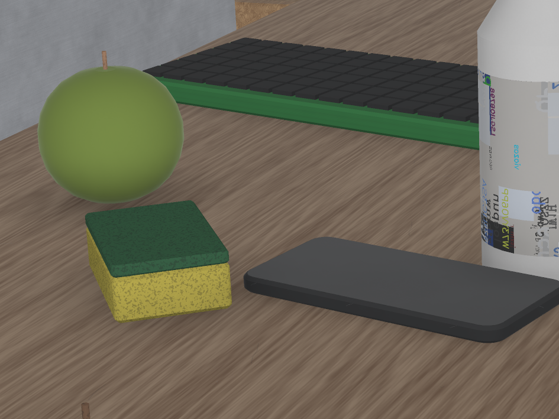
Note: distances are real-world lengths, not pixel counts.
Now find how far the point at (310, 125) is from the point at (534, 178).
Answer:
around 329 mm
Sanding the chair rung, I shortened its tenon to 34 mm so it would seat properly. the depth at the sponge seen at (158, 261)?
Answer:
around 864 mm
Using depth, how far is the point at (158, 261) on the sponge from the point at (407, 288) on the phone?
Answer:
around 117 mm
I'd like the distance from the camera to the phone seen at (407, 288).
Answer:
around 870 mm
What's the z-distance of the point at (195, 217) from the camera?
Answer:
around 922 mm
